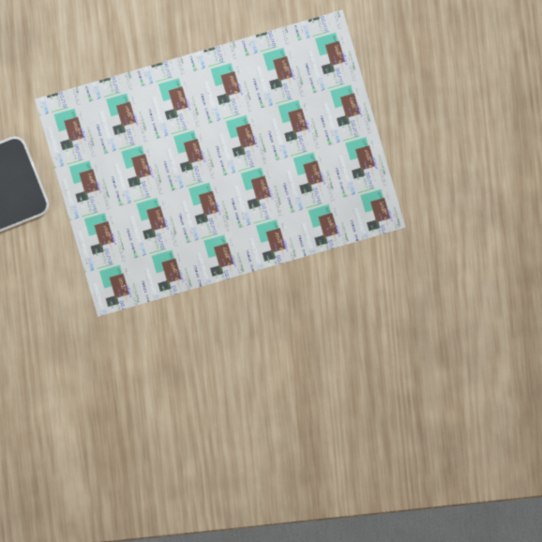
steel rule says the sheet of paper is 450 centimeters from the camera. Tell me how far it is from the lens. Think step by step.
Distance = 450.0 cm (given)
Answer: 450.0 cm
